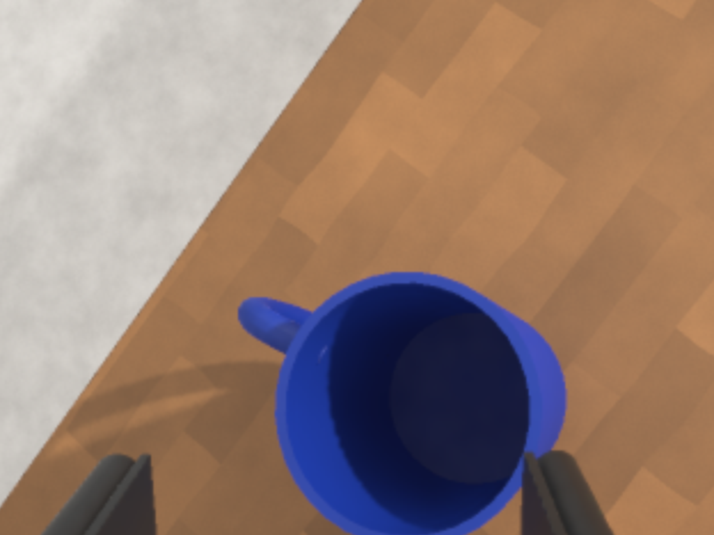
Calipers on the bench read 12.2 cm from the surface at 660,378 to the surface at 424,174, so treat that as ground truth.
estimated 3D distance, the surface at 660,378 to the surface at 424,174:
12.2 cm
